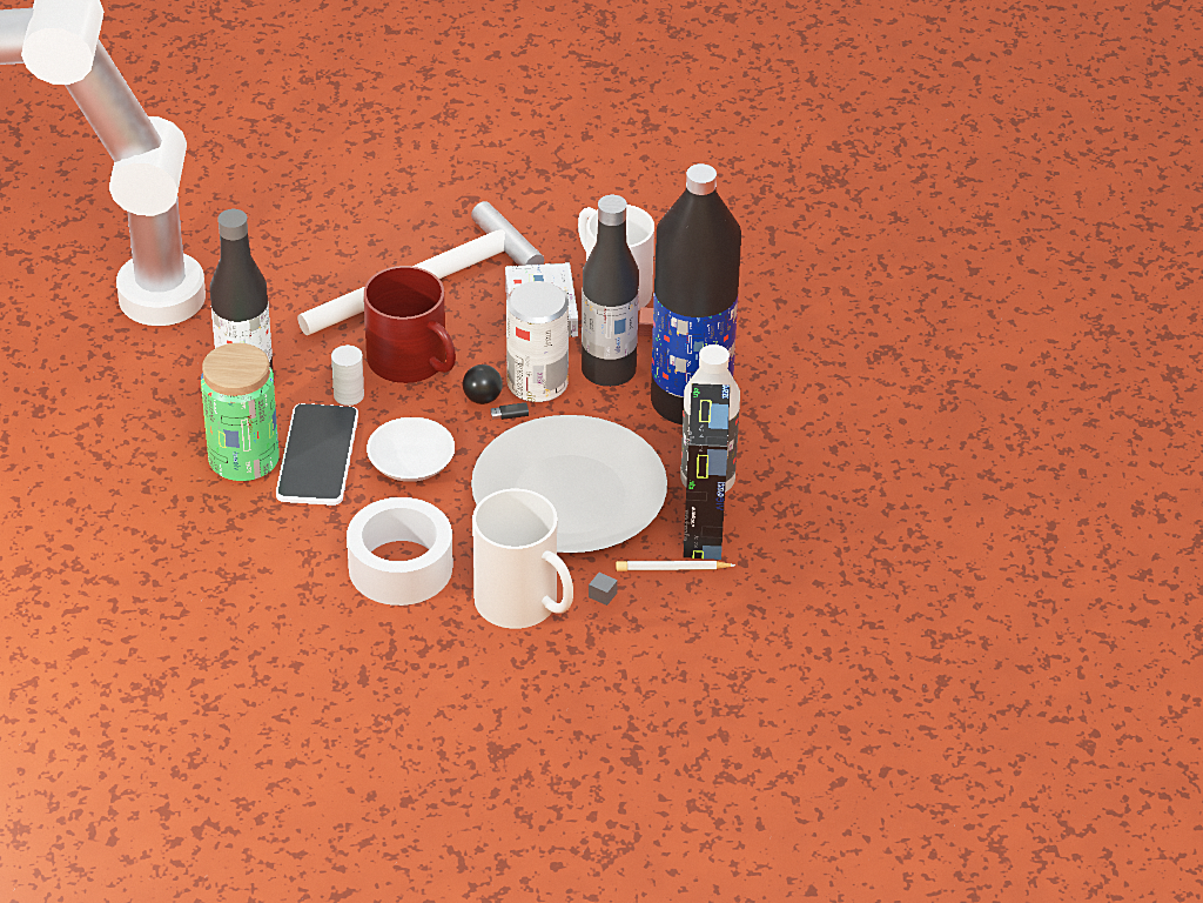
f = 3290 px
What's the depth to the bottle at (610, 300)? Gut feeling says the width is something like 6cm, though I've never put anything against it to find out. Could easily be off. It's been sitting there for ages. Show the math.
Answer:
Actual size ≈ 5.8 cm
Endpoints: (583, 290), (638, 291)
Apparent size = √((638 - 583)² + (291 - 290)²) = 55 px
Distance from the camera = focal length · actual size / apparent size = 3290 · 5.8 / 55 = 346.9 cm
